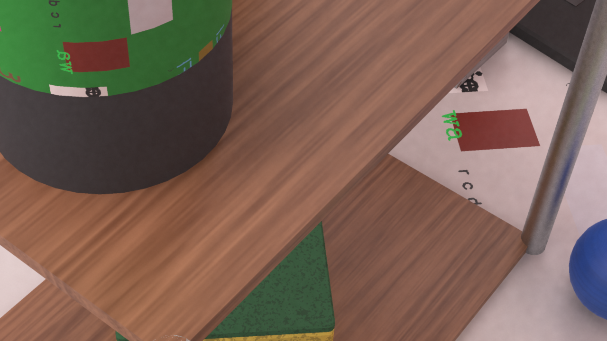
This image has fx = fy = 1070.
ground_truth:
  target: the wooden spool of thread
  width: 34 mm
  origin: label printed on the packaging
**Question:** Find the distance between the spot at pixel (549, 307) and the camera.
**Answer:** Around 589 mm

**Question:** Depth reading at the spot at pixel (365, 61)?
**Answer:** Around 352 mm

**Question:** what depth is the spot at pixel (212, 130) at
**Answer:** Around 317 mm

